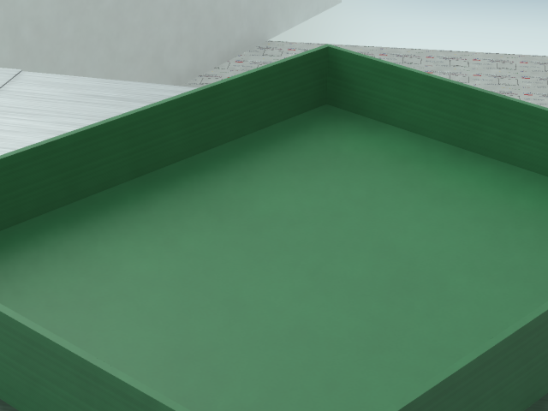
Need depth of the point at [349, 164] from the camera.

0.472 m

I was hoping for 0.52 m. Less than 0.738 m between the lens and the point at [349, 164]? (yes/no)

yes

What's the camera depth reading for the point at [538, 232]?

0.424 m

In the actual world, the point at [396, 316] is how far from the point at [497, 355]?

0.062 m

